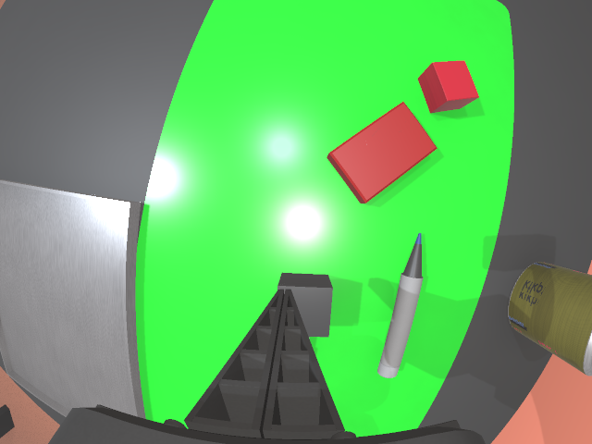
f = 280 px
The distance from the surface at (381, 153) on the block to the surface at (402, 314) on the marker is 4.7 inches.
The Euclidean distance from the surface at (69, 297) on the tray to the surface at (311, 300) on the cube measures 9.7 inches.
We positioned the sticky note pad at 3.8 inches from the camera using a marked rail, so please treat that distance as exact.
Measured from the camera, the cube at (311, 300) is 6.8 inches away.
